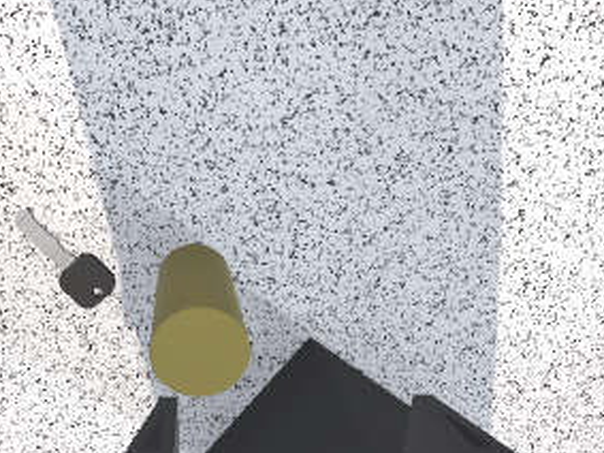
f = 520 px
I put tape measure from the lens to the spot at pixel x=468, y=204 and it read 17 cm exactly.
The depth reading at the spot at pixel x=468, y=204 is 17 cm.
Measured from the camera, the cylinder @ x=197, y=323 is 11 cm away.
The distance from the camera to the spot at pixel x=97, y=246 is 15 cm.
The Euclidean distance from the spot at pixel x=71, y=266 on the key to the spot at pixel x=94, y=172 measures 3 cm.
